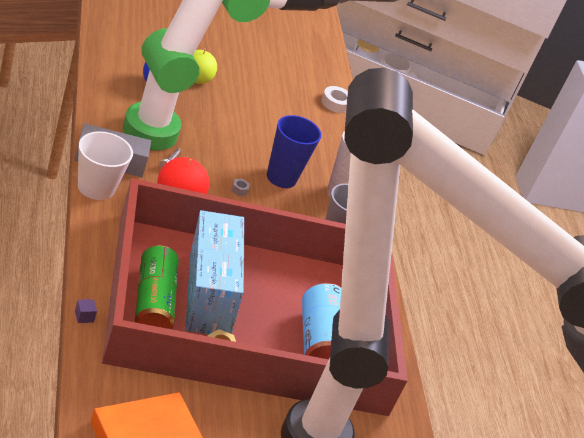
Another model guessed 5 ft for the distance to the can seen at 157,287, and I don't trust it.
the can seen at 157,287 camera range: 6 ft
